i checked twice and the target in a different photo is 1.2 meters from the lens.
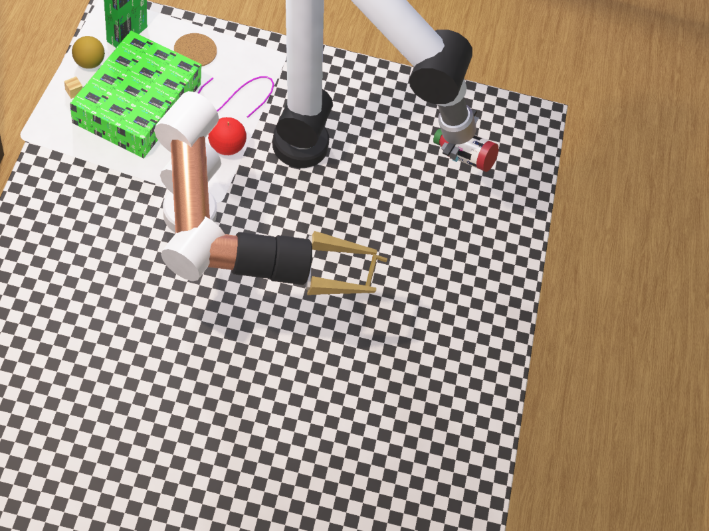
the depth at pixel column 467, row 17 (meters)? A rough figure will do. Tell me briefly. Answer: 3.7 meters.
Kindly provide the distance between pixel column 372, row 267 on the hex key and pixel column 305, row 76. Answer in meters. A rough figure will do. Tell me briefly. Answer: approx 0.4 meters
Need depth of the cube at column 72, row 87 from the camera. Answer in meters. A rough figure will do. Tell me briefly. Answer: About 2.4 meters from the camera.
